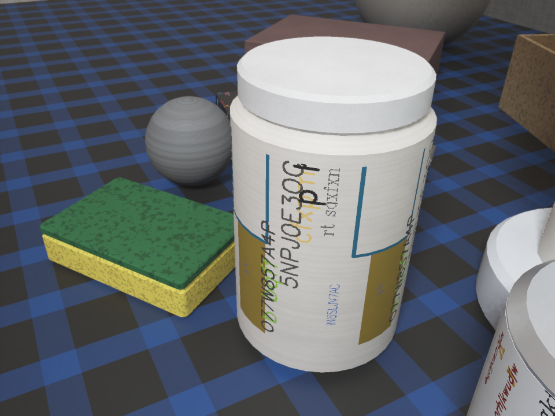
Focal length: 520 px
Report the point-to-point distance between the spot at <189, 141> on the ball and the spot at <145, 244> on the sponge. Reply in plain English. Straight-line distance, the spot at <189, 141> on the ball to the spot at <145, 244> on the sponge: 0.093 m.
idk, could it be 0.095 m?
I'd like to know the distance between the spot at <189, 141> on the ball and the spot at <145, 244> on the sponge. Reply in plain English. Straight-line distance, the spot at <189, 141> on the ball to the spot at <145, 244> on the sponge: 0.093 m.
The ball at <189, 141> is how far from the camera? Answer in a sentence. In camera coordinates, the ball at <189, 141> has a depth of 0.359 m.
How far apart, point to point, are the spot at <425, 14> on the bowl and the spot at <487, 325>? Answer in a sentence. The 3D distance between the spot at <425, 14> on the bowl and the spot at <487, 325> comes to 0.482 m.
